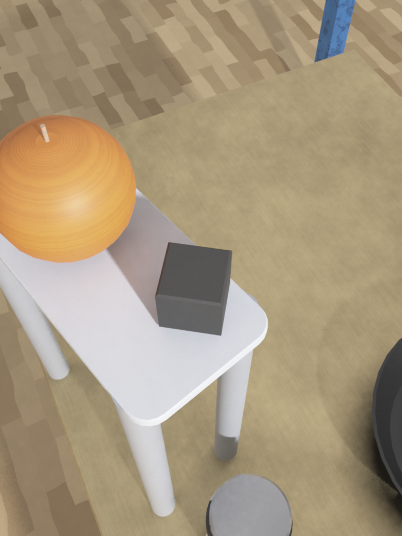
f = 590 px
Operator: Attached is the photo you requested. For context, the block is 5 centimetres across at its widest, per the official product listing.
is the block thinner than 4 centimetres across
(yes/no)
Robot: No.
